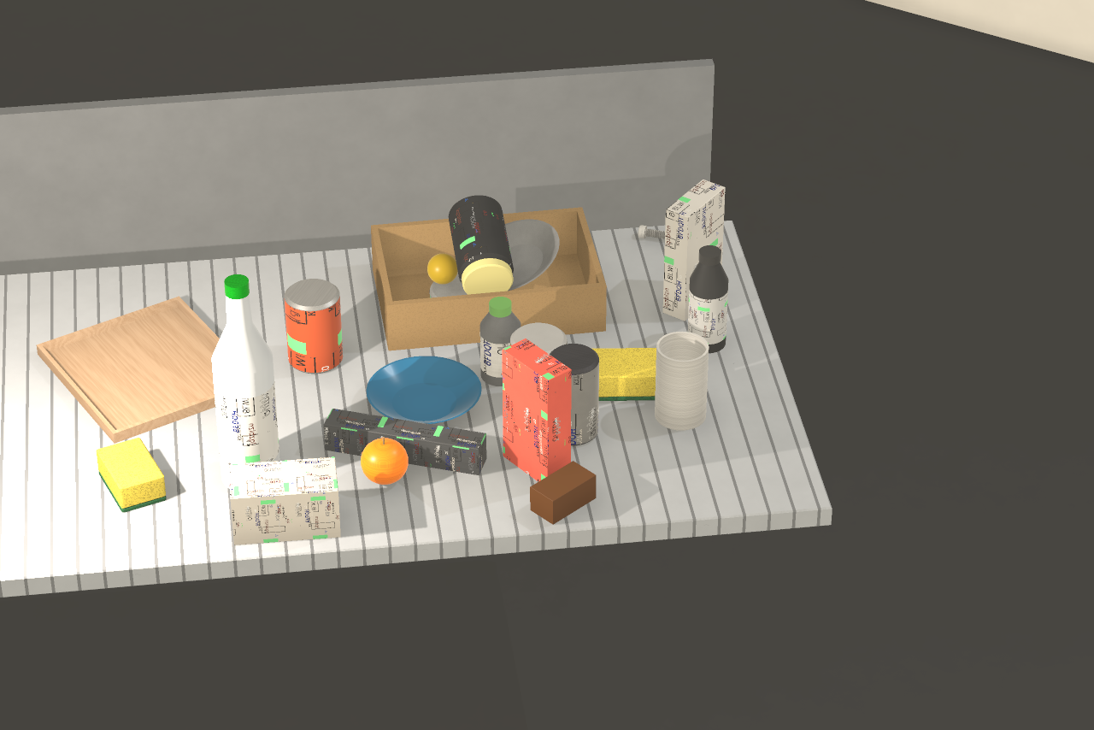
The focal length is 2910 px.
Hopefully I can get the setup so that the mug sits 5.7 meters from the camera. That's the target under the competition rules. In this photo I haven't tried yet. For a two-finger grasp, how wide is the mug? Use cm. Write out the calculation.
Depth ≈ 377.7 cm
Edges: (656, 380), (707, 382)
Size in the image = √((707 - 656)² + (382 - 380)²) = 51 px
Physical size = depth × size in the image / focal length = 377.7 × 51 / 2910 = 6.6 cm
